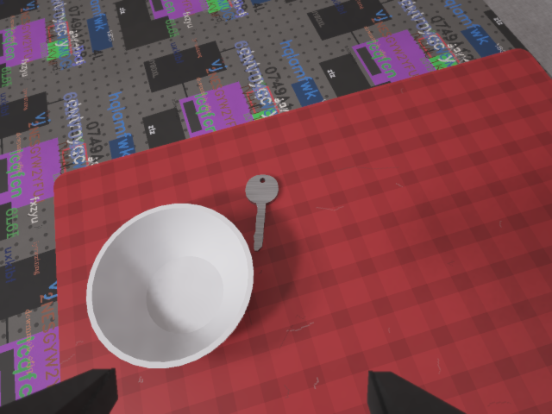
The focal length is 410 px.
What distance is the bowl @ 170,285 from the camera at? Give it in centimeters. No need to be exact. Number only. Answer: 26
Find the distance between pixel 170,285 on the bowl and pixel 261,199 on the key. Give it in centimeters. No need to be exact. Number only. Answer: 8
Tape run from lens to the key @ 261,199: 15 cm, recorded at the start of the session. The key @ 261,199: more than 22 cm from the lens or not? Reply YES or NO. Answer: NO.
